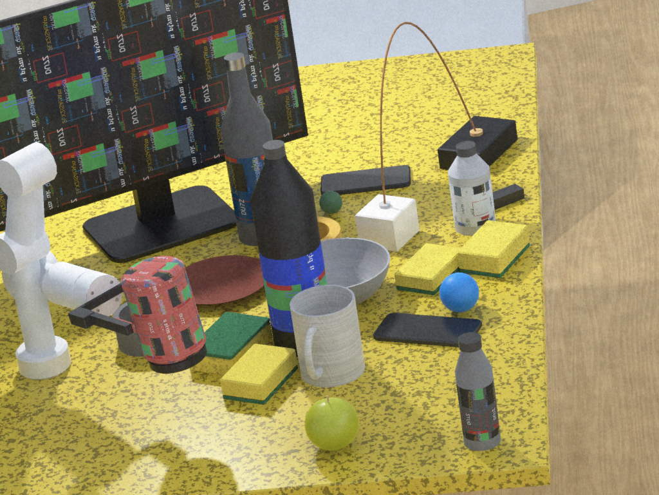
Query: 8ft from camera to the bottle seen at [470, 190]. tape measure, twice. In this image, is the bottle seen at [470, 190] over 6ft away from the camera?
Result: yes
